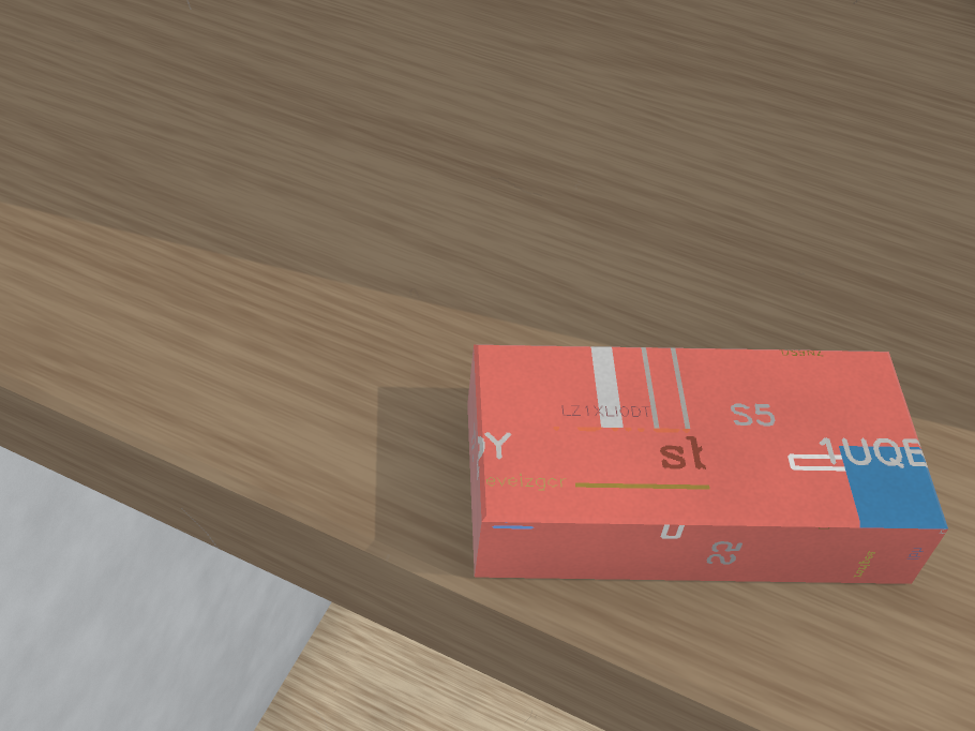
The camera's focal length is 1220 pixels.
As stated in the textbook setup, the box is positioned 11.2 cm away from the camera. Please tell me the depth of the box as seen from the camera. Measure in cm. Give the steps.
Depth ≈ 11.2 cm (your figure)
There's nothing to calculate: the depth is 11.2 cm.
